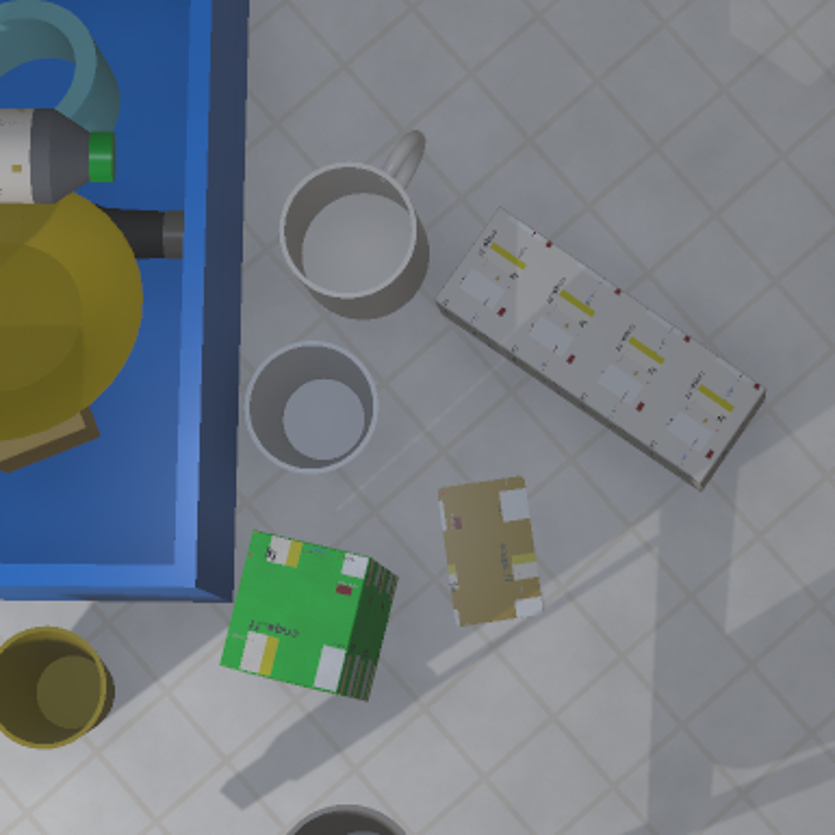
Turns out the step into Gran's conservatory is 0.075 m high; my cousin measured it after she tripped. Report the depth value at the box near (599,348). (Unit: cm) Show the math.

Actual size ≈ 19.6 cm
Endpoints: (466, 256), (736, 442)
Apparent size = √((736 - 466)² + (442 - 256)²) = 328 px
Focal length ≈ 3750 px
Depth = focal length · actual size / apparent size = 3750 · 19.6 / 328 = 224.1 cm
